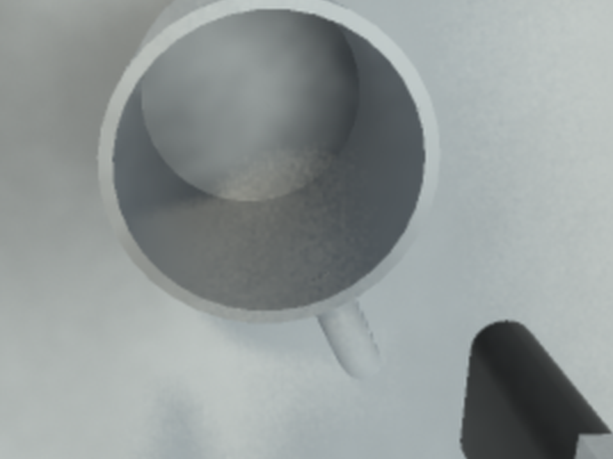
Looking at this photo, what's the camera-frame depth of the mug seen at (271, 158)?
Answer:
About 24.8 cm.
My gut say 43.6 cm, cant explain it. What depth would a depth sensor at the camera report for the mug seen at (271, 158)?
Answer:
About 24.8 cm.
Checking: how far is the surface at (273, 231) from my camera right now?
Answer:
About 22.5 cm.
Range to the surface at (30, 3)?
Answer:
About 22.8 cm.
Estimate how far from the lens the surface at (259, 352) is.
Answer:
About 27.4 cm.
